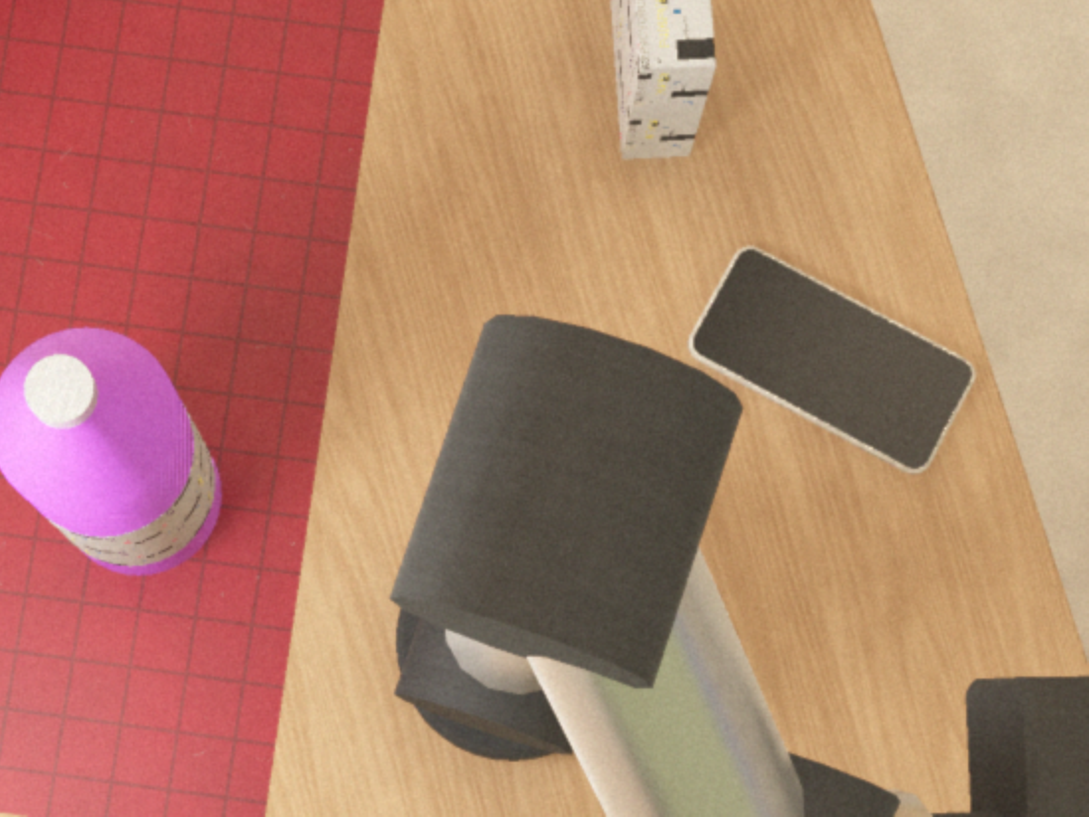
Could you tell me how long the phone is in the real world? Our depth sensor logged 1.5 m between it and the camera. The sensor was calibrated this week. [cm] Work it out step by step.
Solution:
Depth ≈ 150.0 cm (your figure)
Edge pixels: (713, 296), (949, 423)
Size in the image = √((949 - 713)² + (423 - 296)²) = 268 px
Focal length ≈ 2750 px
Actual size = depth × size in the image / focal length = 150.0 × 268 / 2750 = 14.6 cm
